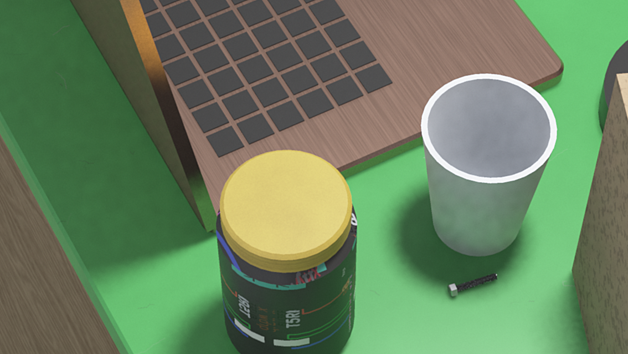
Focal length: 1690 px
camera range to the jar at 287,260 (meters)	0.784
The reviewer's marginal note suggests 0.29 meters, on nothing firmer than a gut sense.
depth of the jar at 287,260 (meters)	0.784
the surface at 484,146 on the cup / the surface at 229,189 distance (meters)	0.174
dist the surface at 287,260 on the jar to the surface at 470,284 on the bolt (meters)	0.151
